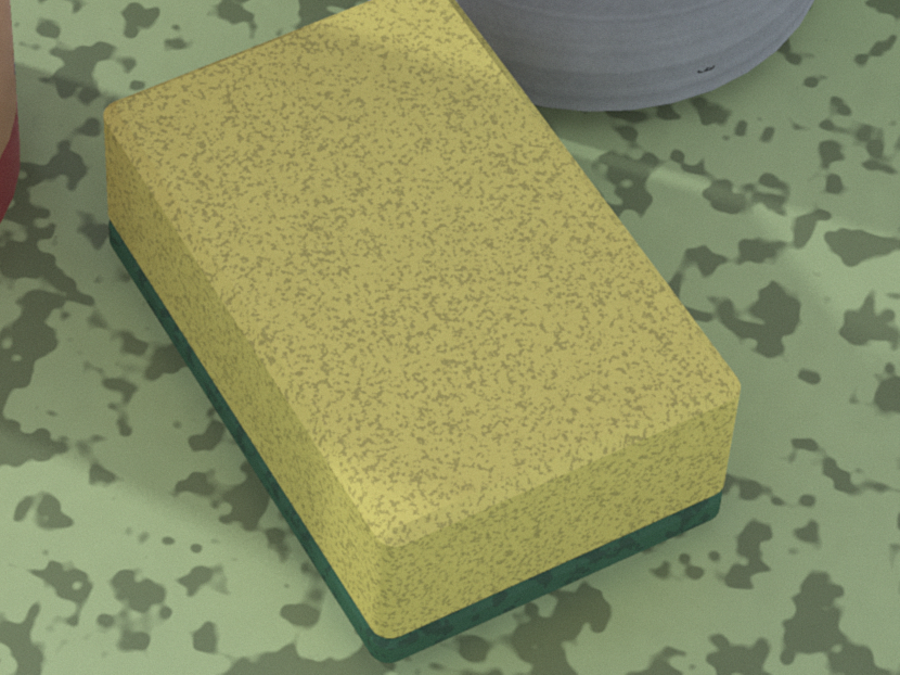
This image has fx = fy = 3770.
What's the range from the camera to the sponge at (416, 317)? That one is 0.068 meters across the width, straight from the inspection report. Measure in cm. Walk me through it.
True size = 6.8 cm (your figure)
Edges: (228, 428), (598, 192)
Size in the image = √((598 - 228)² + (428 - 192)²) = 439 px
Depth = focal length · true size / size in the image = 3770 · 6.8 / 439 = 58.4 cm
